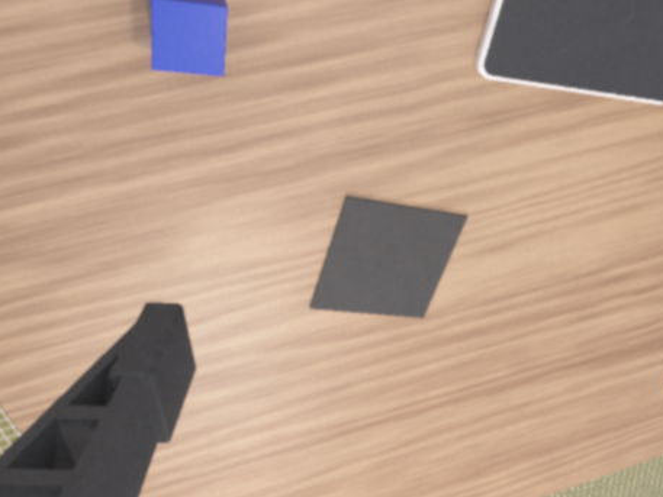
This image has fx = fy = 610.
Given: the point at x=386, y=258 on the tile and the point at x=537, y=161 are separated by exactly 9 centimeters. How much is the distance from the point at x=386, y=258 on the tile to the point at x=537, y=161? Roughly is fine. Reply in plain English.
You said it's 9 centimeters.
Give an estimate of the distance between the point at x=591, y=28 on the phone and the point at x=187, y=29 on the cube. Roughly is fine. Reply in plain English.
17 centimeters
